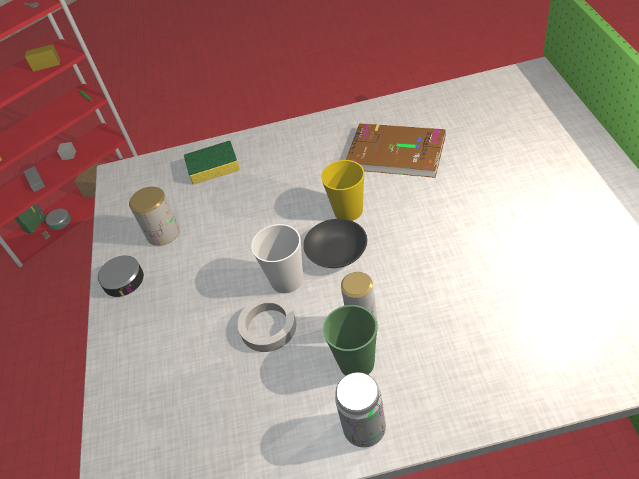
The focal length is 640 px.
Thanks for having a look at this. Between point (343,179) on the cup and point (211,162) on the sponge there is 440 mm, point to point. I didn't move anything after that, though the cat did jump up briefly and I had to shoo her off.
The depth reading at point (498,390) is 1378 mm.
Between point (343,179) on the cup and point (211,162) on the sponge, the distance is 440 mm.
